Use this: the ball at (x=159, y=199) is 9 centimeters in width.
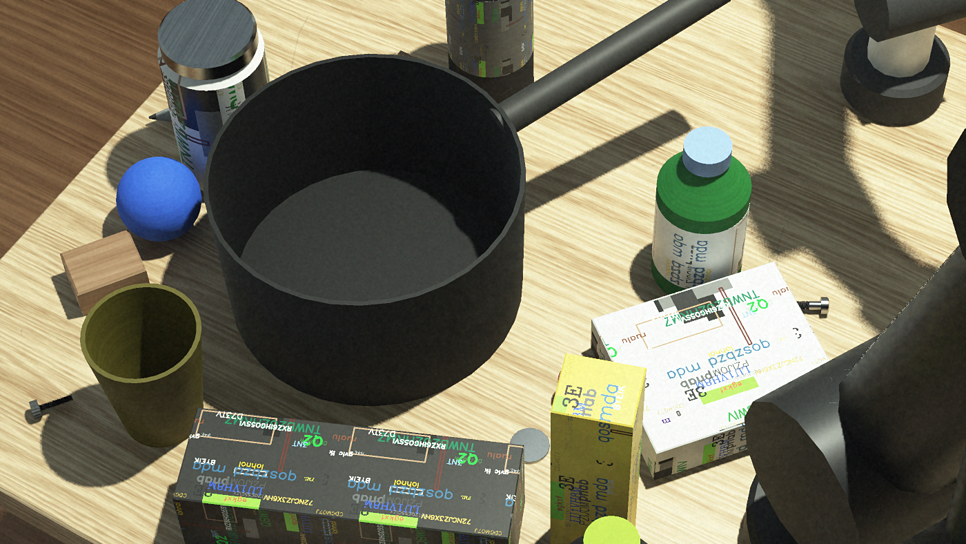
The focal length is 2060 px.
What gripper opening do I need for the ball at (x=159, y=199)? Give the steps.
Real span = 9.0 cm (from the question)
No estimate is needed, so the answer is 9.0 cm.
